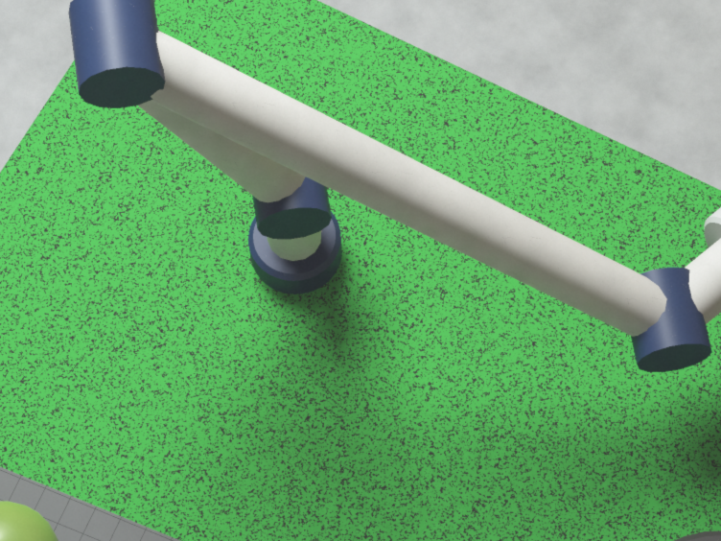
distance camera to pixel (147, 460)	1.71 metres.
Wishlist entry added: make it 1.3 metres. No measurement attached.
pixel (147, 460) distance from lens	1.71 metres.
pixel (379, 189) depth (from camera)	1.5 metres.
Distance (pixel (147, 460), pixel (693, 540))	0.41 metres.
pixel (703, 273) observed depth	1.61 metres.
